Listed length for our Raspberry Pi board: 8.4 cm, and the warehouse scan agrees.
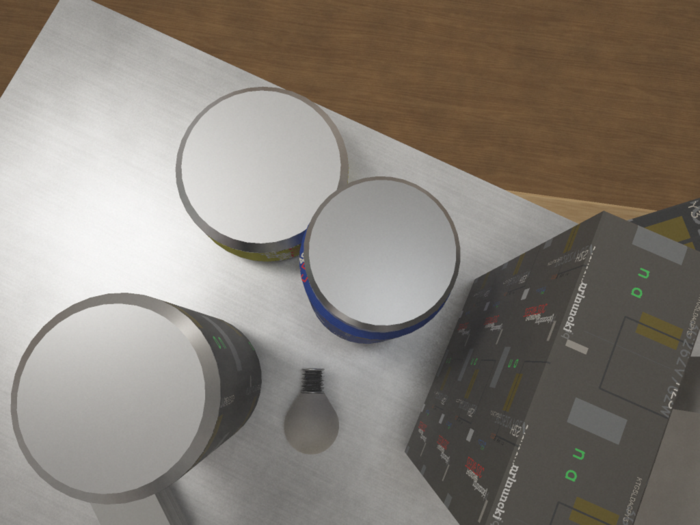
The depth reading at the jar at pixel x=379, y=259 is 20.8 cm.
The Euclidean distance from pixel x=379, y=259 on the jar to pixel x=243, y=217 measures 9.9 cm.
